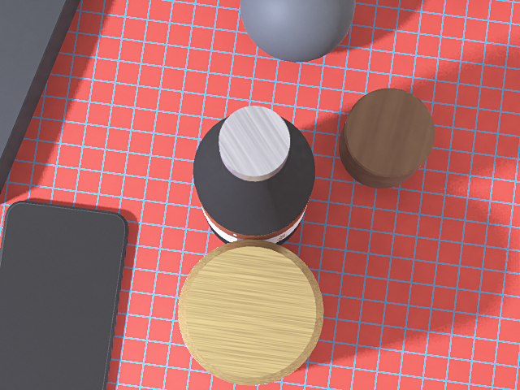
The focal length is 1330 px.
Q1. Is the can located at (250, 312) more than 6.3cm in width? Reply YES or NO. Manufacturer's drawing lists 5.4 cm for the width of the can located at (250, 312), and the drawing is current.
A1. NO

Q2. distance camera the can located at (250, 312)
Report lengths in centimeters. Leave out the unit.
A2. 49.3

